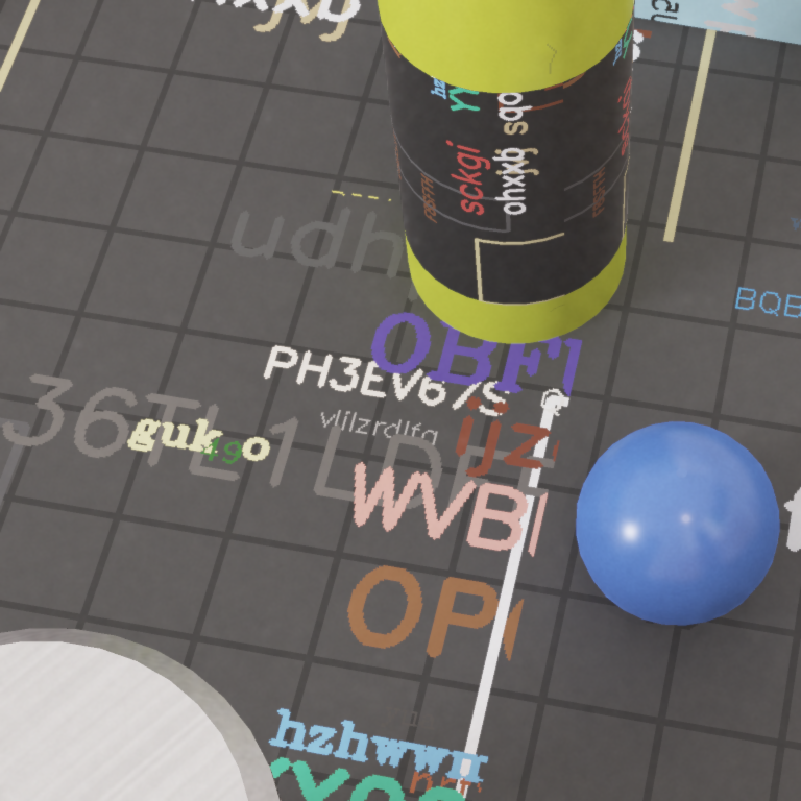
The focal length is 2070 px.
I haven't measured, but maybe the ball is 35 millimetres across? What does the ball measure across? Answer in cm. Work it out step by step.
Distance ≈ 39.8 cm
Edge pixels: (577, 523), (778, 523)
Size in the image = 778 - 577 = 201 px
Physical size = distance × size in the image / focal length = 39.8 × 201 / 2070 = 3.9 cm
